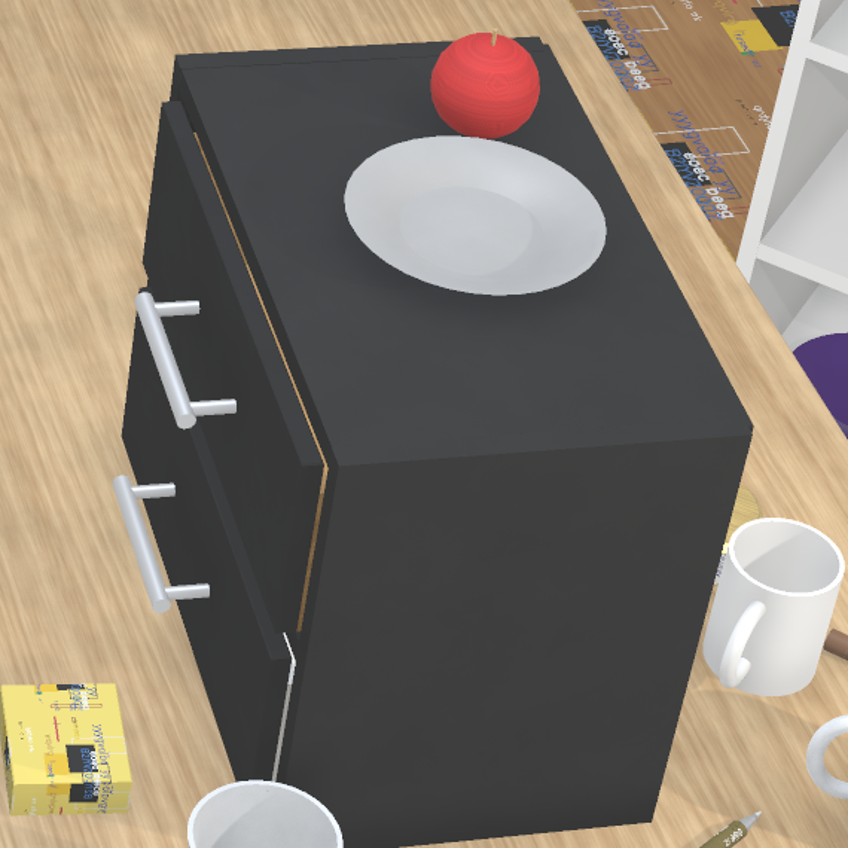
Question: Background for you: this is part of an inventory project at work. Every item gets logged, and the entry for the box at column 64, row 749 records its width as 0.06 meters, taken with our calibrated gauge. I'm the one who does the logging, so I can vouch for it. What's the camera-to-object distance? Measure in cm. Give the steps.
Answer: Real span ~ 6.0 cm, as given
Opposite edges: (2, 750), (126, 747)
Span in pixels = sqrt((126 - 2)**2 + (750 - 747)**2) = 124 px
Focal length ~ 3620 px
Depth = focal length * real span / span in pixels = 3620 * 6.0 / 124 = 175.2 cm
